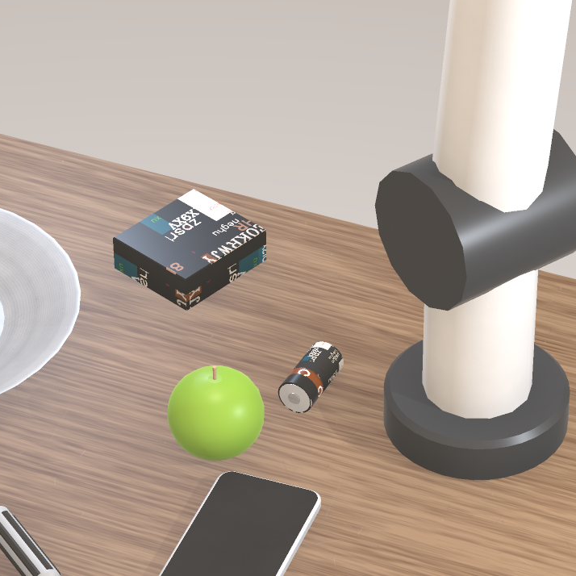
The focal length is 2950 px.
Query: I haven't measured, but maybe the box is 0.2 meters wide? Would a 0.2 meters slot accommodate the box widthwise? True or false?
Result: True.
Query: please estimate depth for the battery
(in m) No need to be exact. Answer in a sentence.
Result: The battery is at a depth of 2 meters.
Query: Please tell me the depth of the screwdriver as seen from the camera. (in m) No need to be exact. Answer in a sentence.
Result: The z-distance from the camera to the screwdriver is 1.9 meters.
